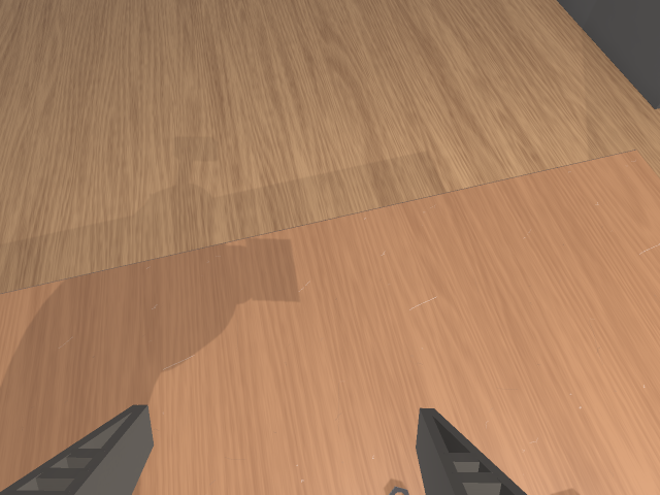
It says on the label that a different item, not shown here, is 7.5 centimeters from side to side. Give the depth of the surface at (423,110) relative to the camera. Approximately 125.7 centimeters
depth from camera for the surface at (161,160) Approximately 122.3 centimeters
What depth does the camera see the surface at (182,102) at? Approximately 134.3 centimeters
